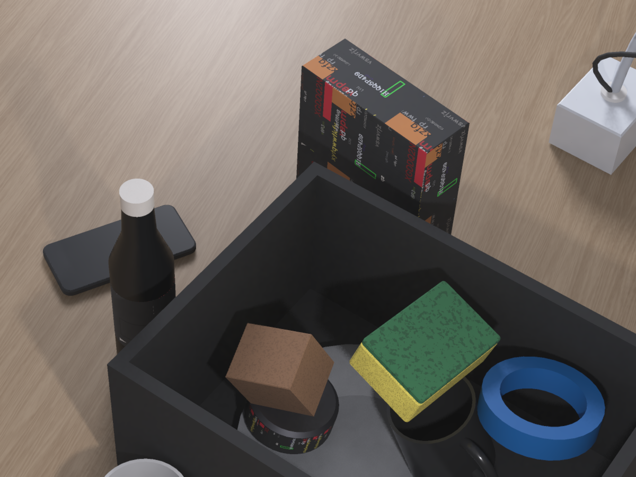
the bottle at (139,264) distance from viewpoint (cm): 134
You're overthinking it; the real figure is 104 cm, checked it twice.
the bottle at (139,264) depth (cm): 104
